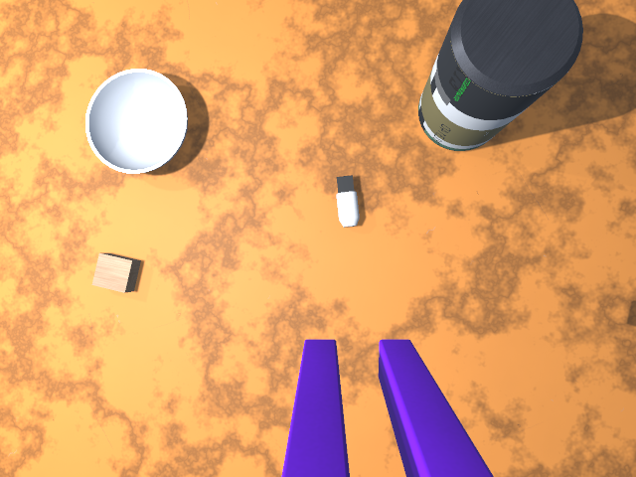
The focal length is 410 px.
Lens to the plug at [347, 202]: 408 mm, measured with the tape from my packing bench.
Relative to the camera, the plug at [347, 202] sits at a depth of 408 mm.
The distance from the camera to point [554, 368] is 400 mm.
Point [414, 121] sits 422 mm from the camera.
